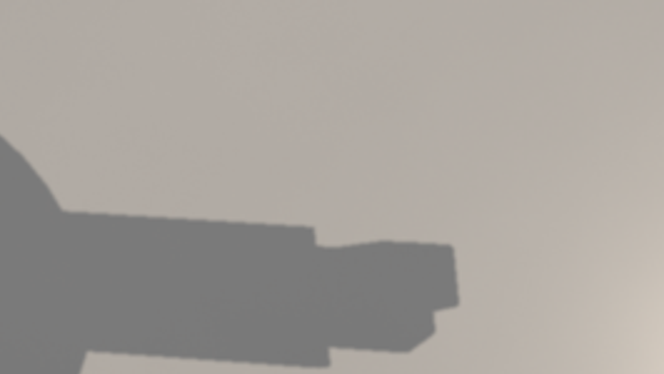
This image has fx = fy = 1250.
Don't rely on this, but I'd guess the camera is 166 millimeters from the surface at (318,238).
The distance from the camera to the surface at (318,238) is 211 millimeters.
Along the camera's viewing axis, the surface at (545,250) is 212 millimeters out.
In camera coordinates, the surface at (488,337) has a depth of 214 millimeters.
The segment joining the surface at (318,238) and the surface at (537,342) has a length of 41 millimeters.
